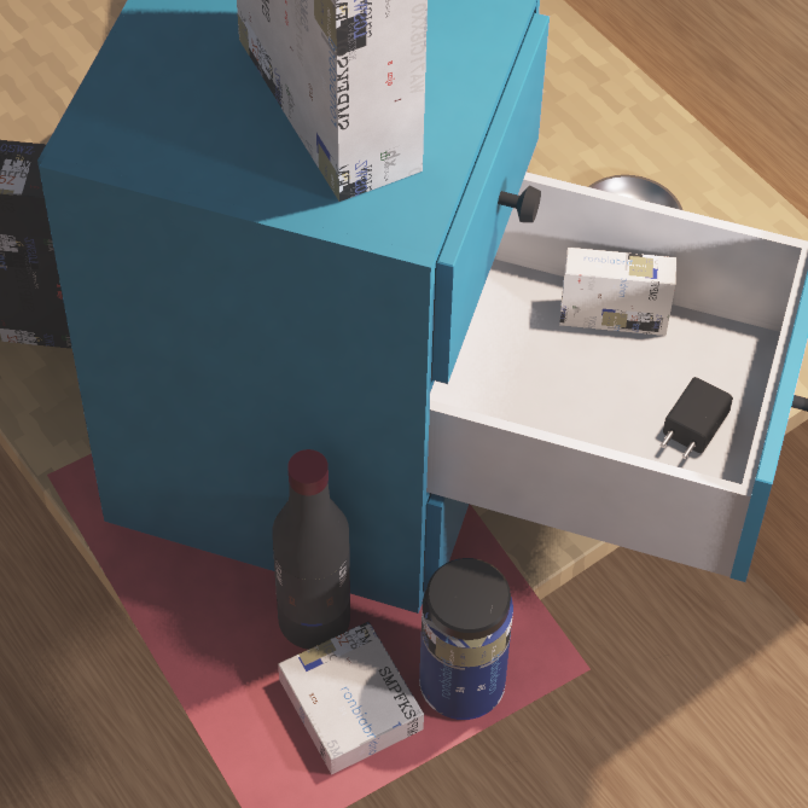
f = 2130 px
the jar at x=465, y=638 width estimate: 0.07 m
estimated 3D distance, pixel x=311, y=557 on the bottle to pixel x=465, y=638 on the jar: 0.13 m
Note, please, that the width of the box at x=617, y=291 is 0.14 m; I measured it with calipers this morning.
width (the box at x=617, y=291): 0.14 m
